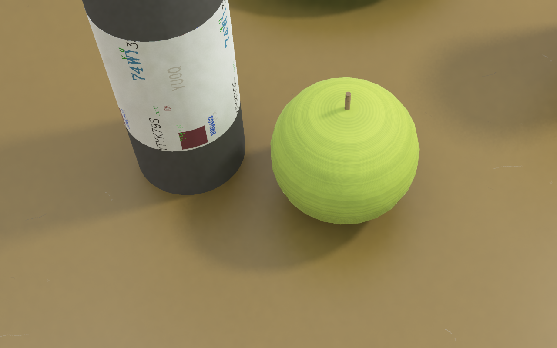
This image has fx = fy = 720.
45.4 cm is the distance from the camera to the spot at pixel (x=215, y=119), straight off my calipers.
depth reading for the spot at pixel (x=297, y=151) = 43.6 cm
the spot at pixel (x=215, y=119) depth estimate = 45.4 cm
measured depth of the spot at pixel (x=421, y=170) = 51.4 cm
